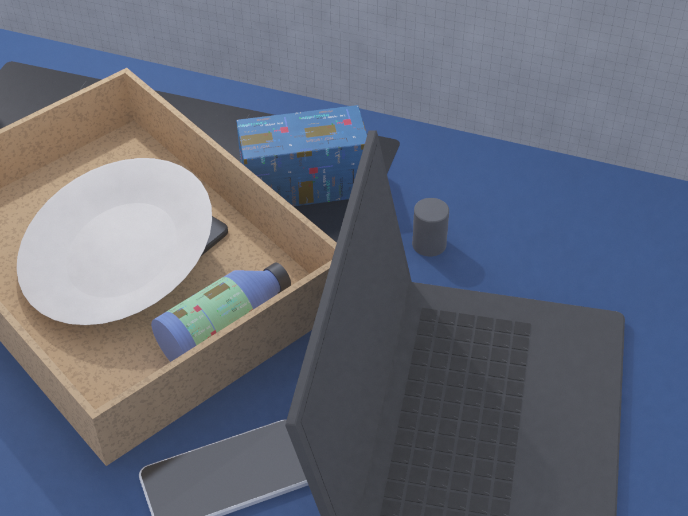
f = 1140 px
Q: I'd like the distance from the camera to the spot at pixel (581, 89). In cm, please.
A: approx. 161.7cm
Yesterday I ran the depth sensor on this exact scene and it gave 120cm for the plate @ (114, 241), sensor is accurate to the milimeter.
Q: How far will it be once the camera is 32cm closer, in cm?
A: 88cm
